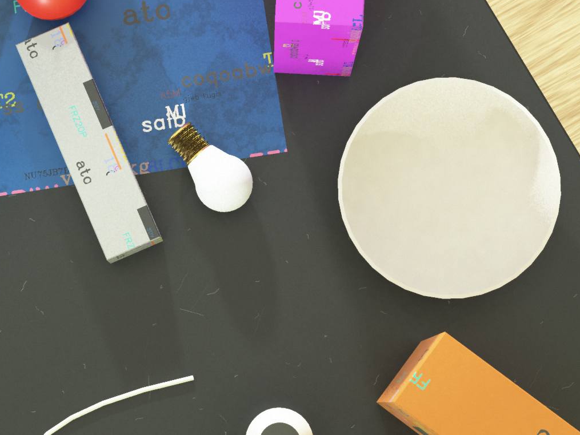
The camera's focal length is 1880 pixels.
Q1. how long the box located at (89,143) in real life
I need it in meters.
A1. 0.19

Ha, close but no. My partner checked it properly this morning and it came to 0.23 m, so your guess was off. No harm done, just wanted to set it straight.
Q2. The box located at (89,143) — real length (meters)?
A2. 0.23

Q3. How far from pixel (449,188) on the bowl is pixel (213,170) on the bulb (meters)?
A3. 0.23

